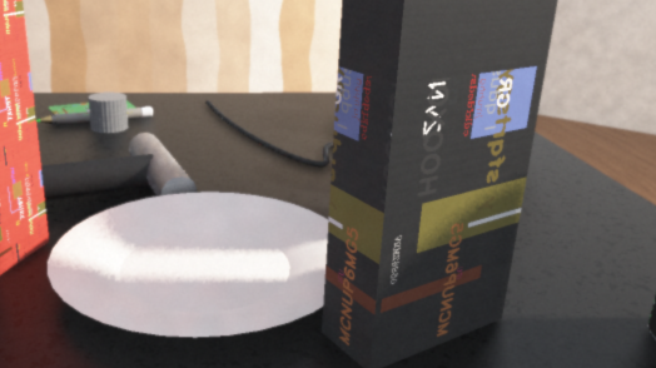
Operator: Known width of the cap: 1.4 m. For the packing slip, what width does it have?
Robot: Roughly 1.4 inches. The 1.4 m figure must have the wrong number or unit.
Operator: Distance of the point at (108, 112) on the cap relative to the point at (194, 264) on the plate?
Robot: I'd say 11.5 inches.
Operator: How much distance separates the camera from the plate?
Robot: It's 15.4 inches away.
